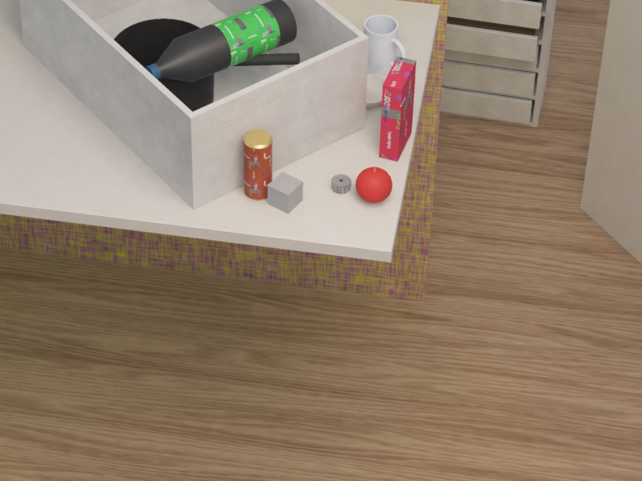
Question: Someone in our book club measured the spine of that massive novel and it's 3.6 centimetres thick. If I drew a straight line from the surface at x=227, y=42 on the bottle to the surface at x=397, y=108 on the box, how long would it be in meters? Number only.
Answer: 0.34

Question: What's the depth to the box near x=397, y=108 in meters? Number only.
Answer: 3.77

